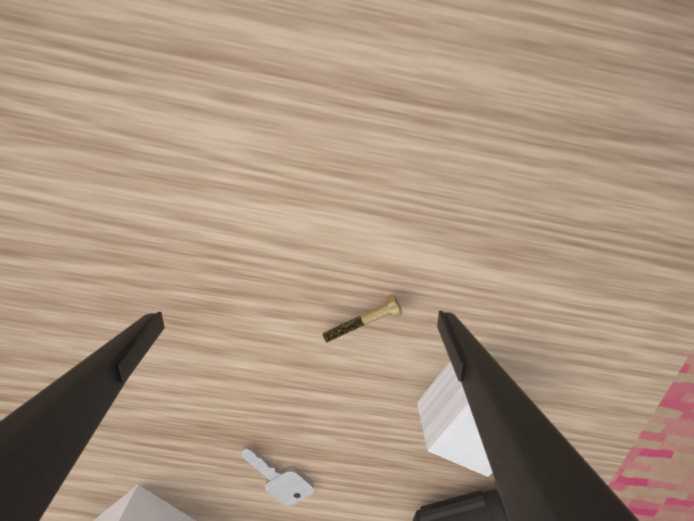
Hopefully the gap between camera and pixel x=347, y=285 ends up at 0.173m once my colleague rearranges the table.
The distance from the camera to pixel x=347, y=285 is 0.172m.
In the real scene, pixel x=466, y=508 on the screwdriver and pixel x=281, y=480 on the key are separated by 0.095m, point to point.
